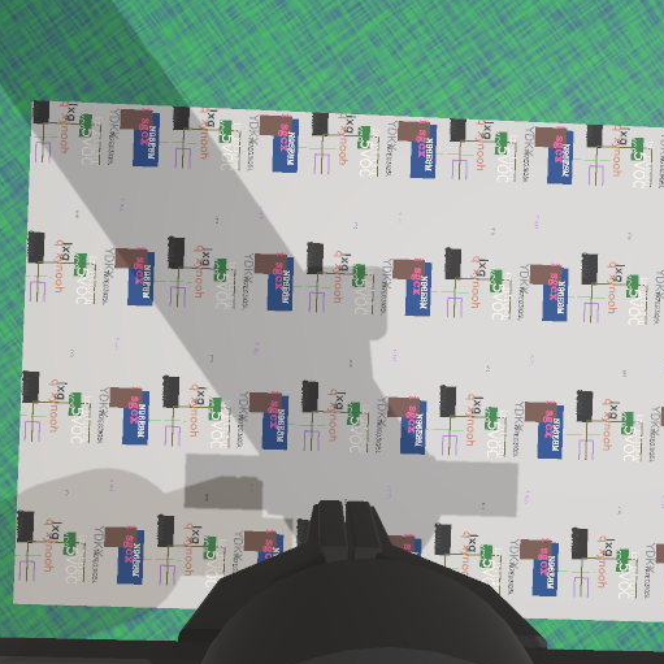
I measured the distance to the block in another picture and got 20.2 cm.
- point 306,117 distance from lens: 22.9 cm
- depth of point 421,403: 23.2 cm
